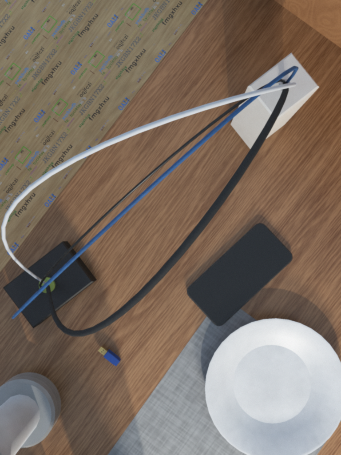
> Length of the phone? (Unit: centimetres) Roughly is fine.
16
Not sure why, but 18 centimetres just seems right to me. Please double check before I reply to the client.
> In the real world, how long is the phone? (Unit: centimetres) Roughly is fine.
16
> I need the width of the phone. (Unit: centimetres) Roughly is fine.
8
